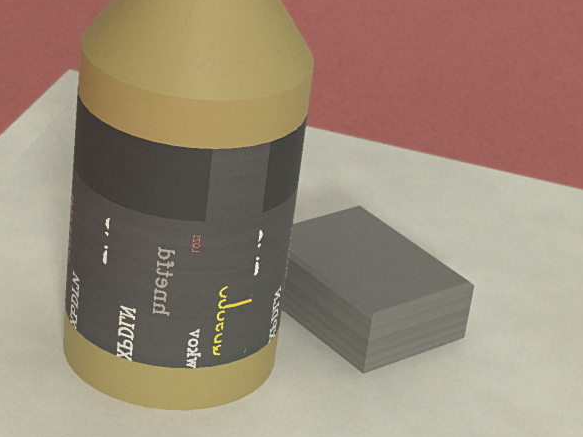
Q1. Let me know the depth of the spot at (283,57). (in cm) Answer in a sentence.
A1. The spot at (283,57) is at a depth of 48.3 centimetres.

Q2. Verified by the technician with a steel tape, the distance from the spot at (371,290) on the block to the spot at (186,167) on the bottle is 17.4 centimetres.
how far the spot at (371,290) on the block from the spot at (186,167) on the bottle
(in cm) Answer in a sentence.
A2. Measured point to point, the spot at (371,290) on the block and the spot at (186,167) on the bottle are 17.4 centimetres apart.

